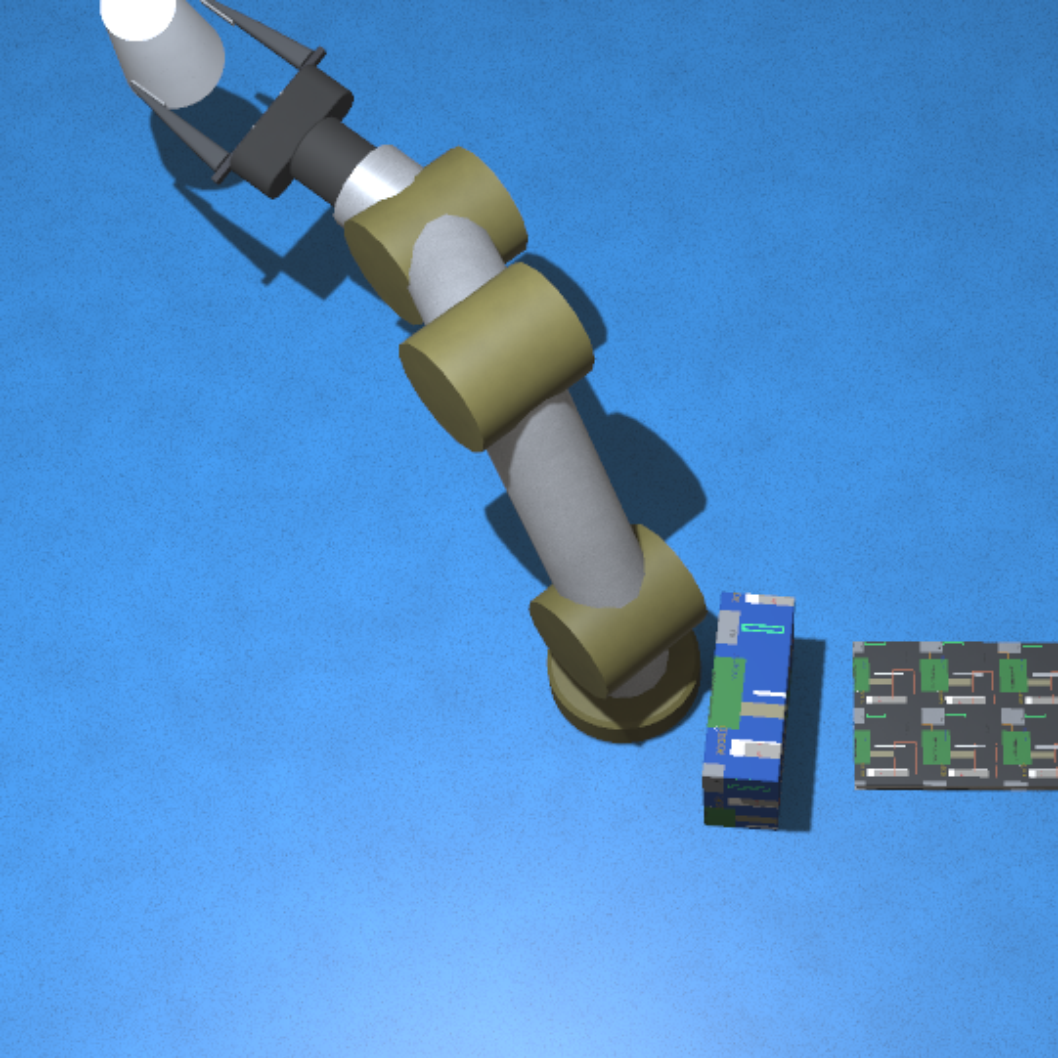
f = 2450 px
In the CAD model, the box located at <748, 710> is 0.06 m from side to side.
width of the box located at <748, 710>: 0.06 m
